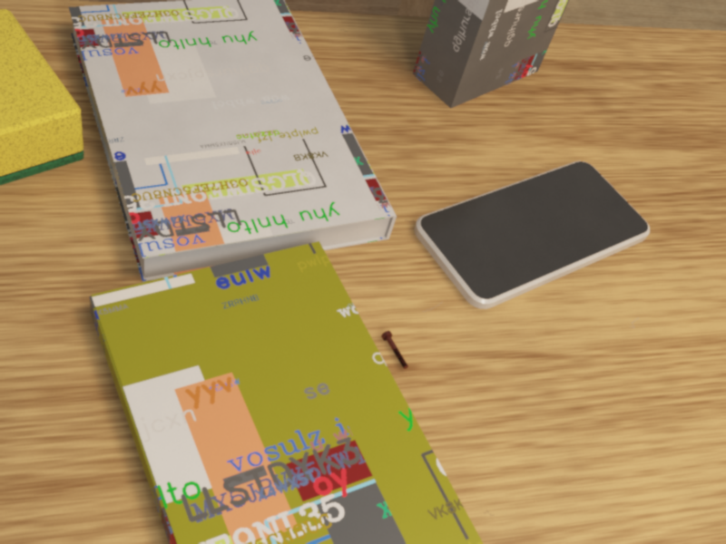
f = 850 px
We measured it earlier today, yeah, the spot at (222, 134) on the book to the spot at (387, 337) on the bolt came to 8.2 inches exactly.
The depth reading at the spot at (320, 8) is 113.7 inches.
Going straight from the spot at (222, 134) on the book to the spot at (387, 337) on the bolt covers 8.2 inches.
